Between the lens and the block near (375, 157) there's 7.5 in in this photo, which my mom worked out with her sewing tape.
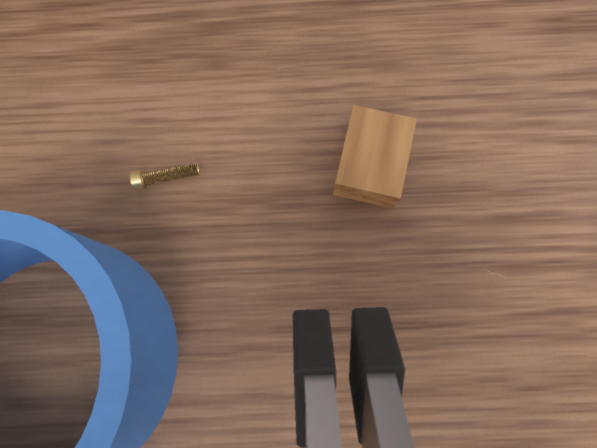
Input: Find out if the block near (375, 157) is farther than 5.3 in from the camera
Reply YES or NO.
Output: YES.
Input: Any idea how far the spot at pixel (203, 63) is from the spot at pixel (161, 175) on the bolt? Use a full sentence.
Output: Taking depth into account, the spot at pixel (161, 175) on the bolt and the spot at pixel (203, 63) are 2.3 in apart.
